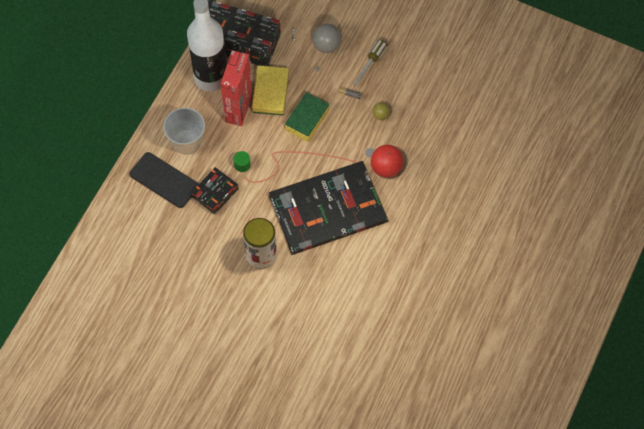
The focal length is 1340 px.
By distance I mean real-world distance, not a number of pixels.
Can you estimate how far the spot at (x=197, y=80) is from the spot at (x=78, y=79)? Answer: approx. 2.9 feet
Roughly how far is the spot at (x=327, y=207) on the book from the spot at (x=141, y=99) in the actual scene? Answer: approx. 3.5 feet
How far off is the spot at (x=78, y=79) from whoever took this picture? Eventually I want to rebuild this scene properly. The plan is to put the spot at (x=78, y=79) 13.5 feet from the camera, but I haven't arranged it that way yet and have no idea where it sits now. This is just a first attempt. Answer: approx. 12.4 feet
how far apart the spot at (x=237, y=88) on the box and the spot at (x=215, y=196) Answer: approx. 0.8 feet
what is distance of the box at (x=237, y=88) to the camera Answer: approx. 9.2 feet
